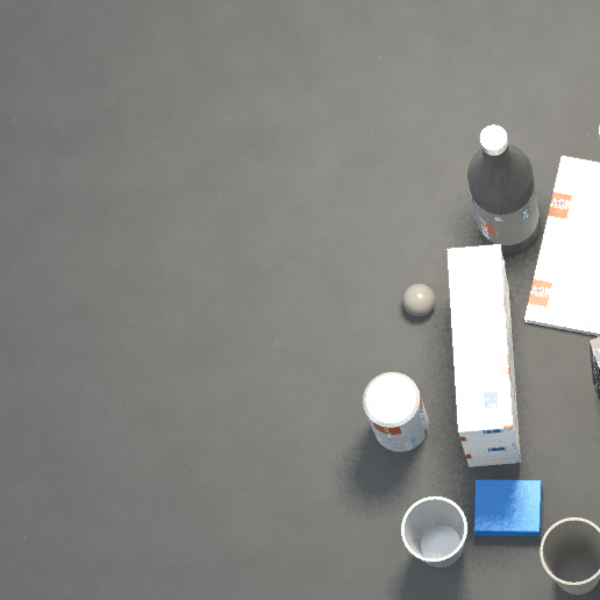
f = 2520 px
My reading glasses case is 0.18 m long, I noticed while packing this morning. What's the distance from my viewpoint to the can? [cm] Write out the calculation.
Physical span ≈ 6.2 cm
Edge pixels: (370, 420), (422, 403)
Apparent span = √((422 - 370)² + (420 - 403)²) = 55 px
Depth = focal length · physical span / apparent span = 2520 · 6.2 / 55 = 284.1 cm
